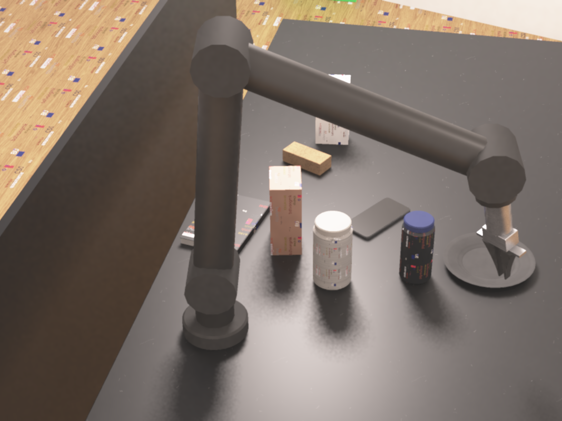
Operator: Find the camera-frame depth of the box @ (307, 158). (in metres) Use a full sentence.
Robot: Along the camera's viewing axis, the box @ (307, 158) is 2.6 meters out.
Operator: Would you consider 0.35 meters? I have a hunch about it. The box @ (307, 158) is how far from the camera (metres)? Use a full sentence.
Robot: The box @ (307, 158) sits 2.6 meters from the camera.
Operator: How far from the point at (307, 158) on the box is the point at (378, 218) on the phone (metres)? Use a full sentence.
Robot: From the point at (378, 218) on the phone to the point at (307, 158) on the box it is 0.26 meters.
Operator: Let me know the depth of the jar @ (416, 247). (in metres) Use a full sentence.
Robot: The range from the camera to the jar @ (416, 247) is 2.2 meters.
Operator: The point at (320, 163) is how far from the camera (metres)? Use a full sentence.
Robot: Seen from the camera, the point at (320, 163) lies at a depth of 2.58 meters.
